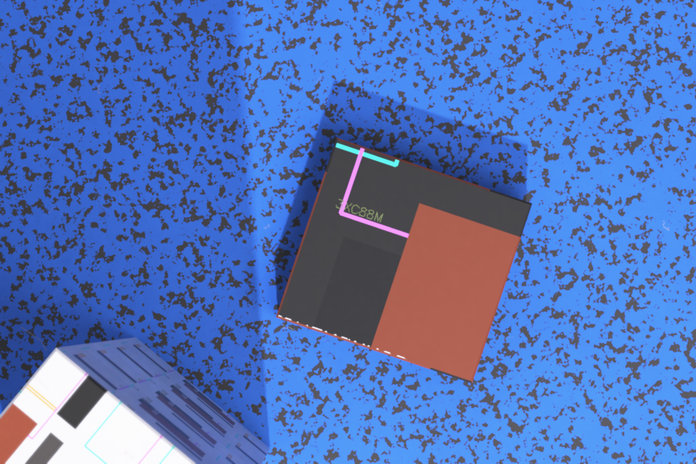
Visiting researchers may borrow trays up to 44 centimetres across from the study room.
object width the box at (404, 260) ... 8 centimetres
